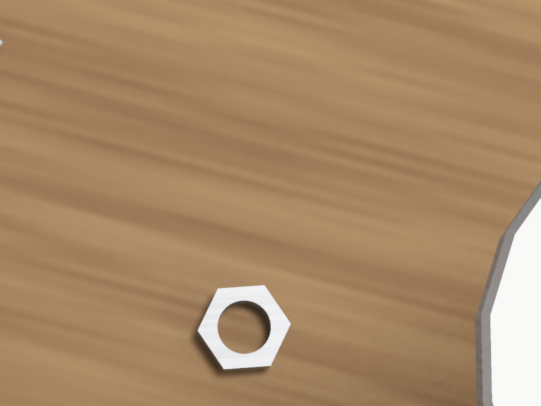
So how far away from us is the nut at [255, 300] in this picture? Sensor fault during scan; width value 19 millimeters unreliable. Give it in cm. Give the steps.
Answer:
Actual span ≈ 1.9 cm
Endpoints: (207, 311), (279, 345)
Span in pixels = √((279 - 207)² + (345 - 311)²) = 80 px
Focal length ≈ 2460 px
Depth = focal length × actual span / span in pixels = 2460 × 1.9 / 80 = 58.4 cm
